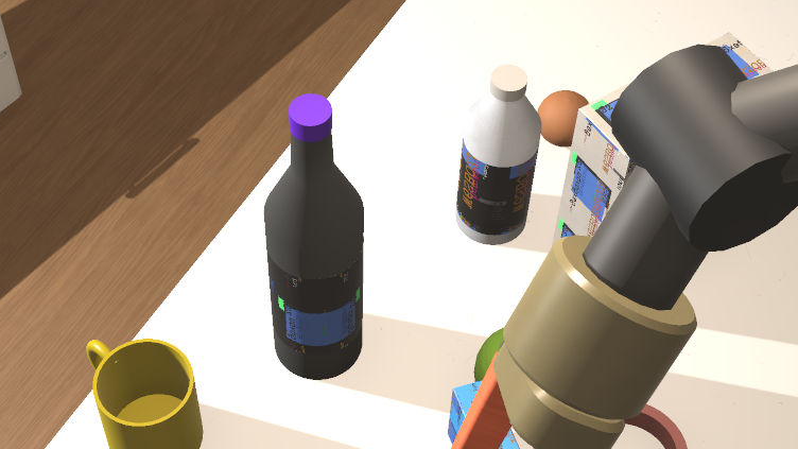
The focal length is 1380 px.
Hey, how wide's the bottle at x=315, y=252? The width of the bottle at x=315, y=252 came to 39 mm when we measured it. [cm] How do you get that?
Real size = 3.9 cm (given)
So the width is 3.9 cm.
